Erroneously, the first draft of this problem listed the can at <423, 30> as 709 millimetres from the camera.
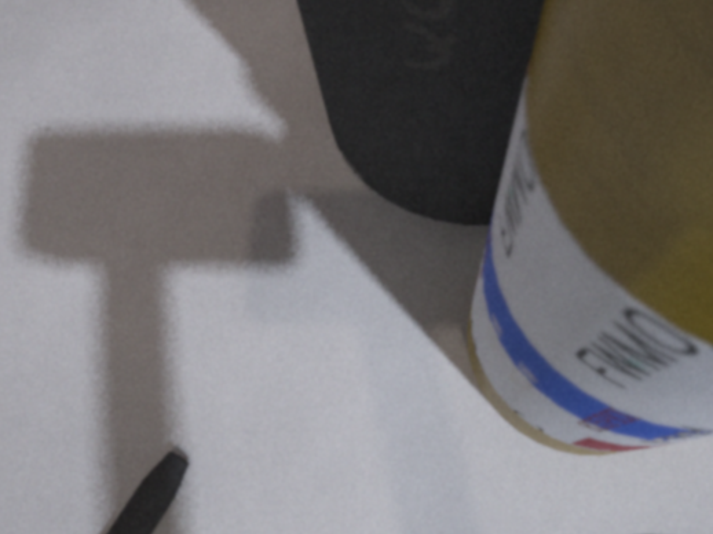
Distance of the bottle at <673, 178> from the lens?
about 33 millimetres
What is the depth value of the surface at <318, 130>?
about 150 millimetres
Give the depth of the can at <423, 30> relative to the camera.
about 79 millimetres
